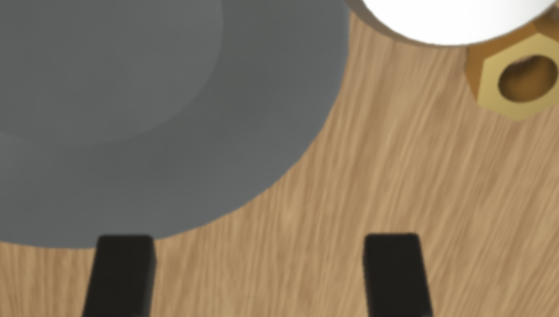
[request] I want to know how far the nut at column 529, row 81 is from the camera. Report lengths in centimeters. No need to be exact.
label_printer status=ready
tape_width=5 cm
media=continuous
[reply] Its depth is about 33 cm.
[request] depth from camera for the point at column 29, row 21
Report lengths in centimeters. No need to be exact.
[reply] Somewhere near 30 cm.
